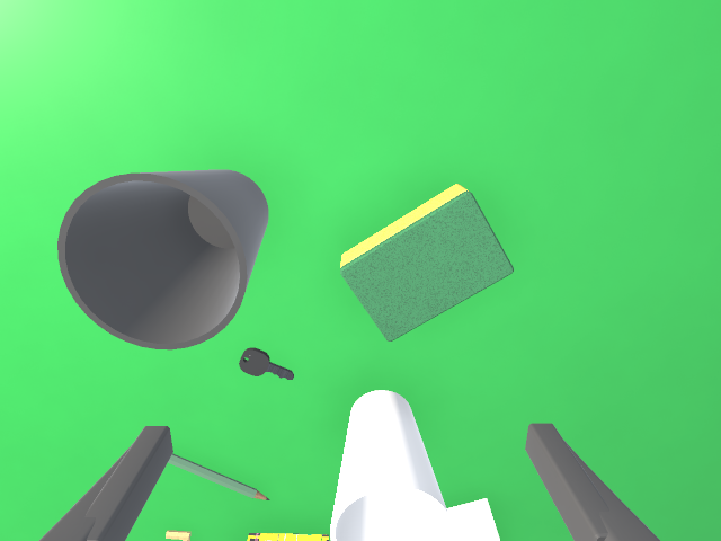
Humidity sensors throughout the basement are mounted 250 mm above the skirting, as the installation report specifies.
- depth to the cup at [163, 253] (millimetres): 250
